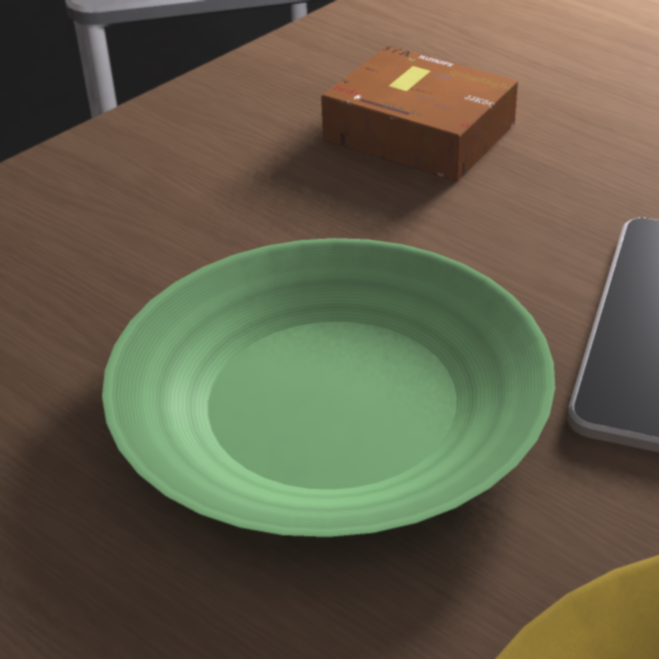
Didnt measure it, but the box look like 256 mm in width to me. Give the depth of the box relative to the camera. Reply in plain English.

Approximately 641 mm.

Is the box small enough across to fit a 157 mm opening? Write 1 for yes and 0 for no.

1

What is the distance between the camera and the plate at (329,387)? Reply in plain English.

It's roughly 508 mm from the lens.

